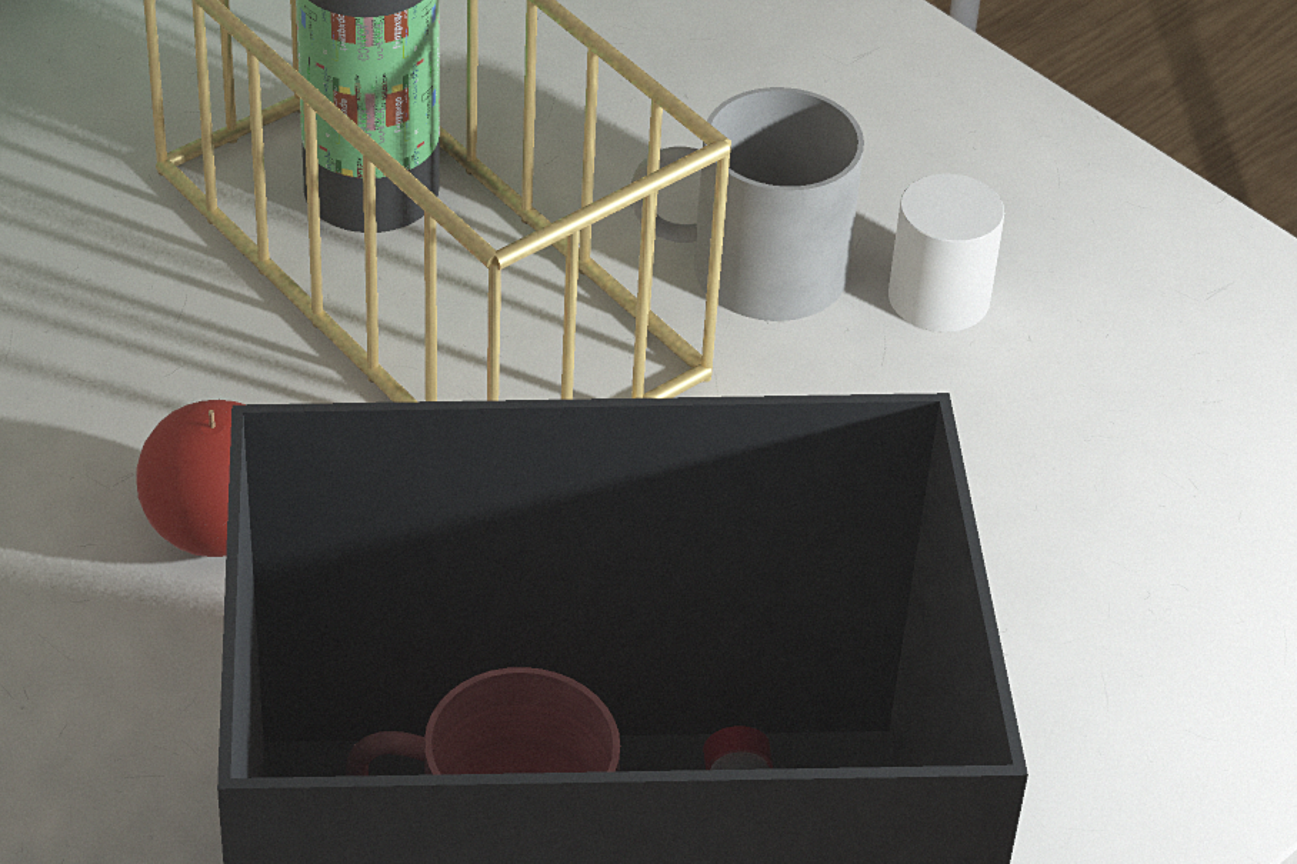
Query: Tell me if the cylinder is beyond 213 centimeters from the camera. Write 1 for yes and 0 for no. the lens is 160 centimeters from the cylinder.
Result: 0
